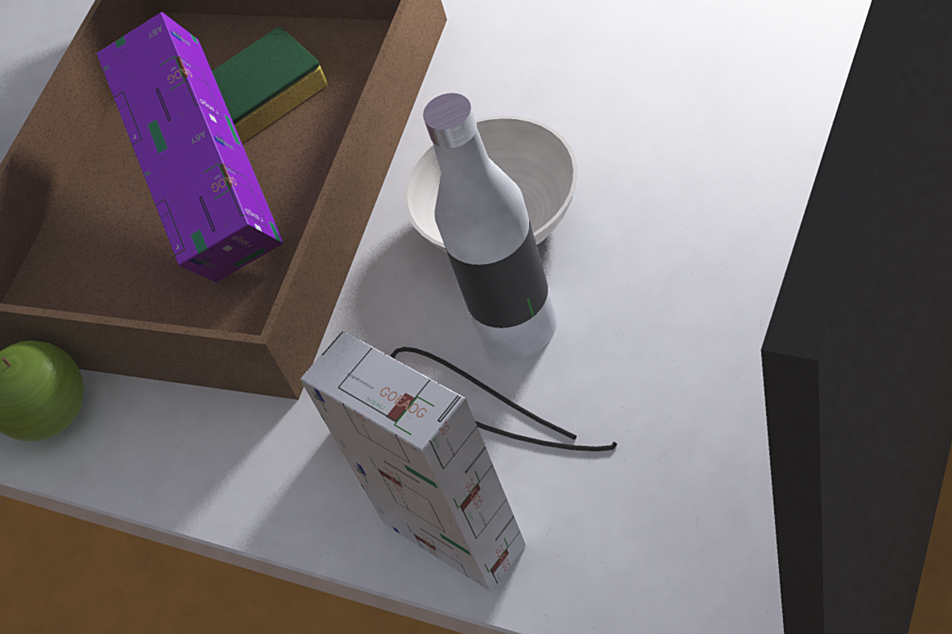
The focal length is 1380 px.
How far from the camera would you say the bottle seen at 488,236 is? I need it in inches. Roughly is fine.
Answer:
Around 35 in.
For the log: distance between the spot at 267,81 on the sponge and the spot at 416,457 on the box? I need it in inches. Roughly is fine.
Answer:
Around 21 in.
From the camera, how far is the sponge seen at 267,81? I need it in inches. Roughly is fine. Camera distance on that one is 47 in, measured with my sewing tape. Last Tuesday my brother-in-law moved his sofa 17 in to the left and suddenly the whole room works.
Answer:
47 in.
